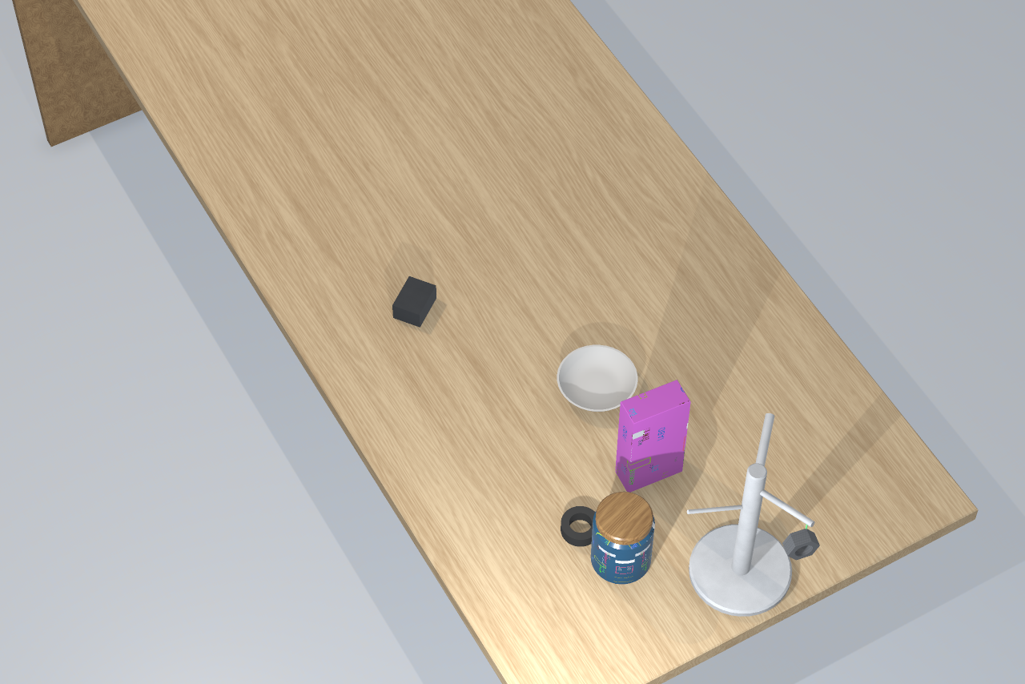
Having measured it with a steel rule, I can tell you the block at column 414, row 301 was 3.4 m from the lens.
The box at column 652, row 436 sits 3.15 m from the camera.
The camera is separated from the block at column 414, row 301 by 3.4 m.
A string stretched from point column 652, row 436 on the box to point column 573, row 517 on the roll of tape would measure 0.17 m.
